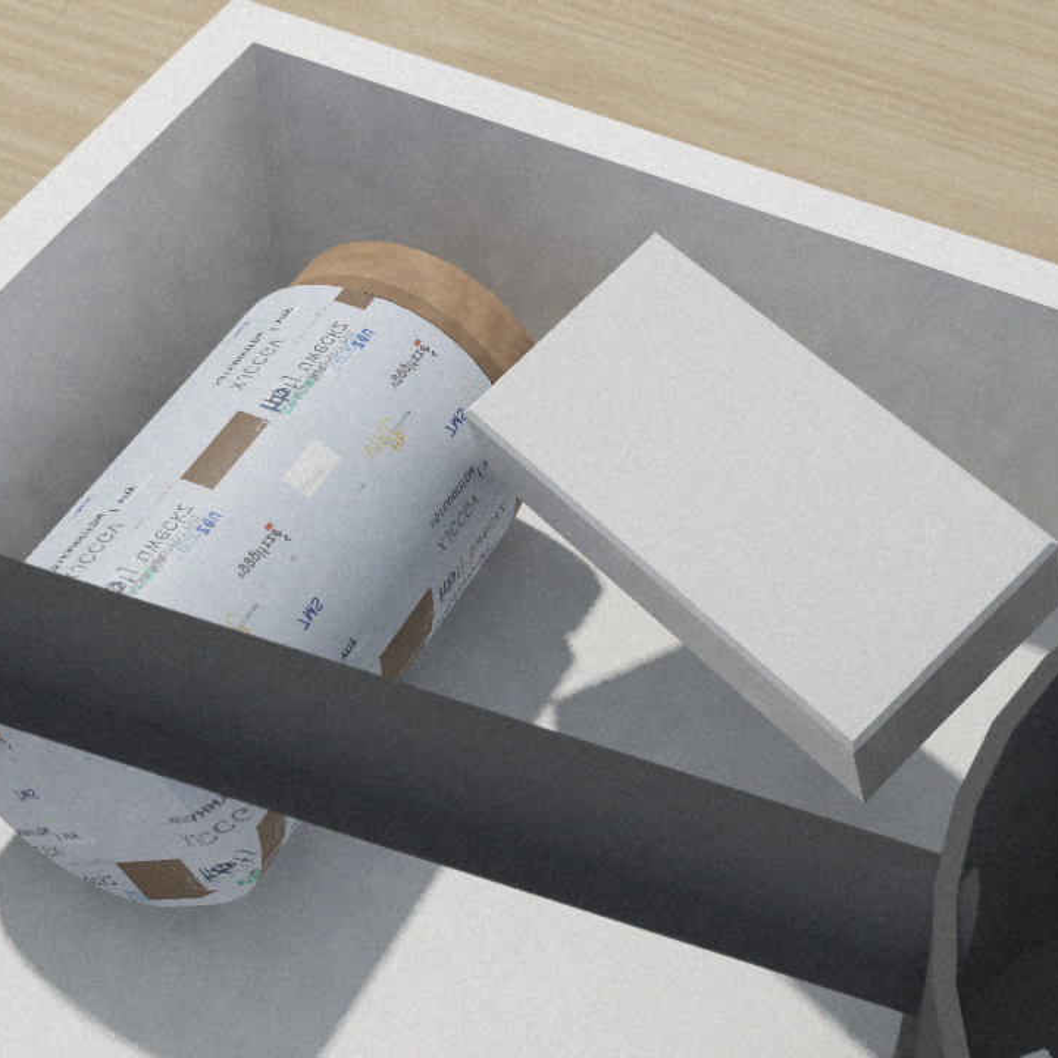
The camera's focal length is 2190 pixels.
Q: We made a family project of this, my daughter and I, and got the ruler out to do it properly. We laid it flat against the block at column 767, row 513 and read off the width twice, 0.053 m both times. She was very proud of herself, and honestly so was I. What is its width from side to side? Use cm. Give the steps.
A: Real size ~ 5.3 cm, as given
There's nothing to calculate: the width is 5.3 cm.
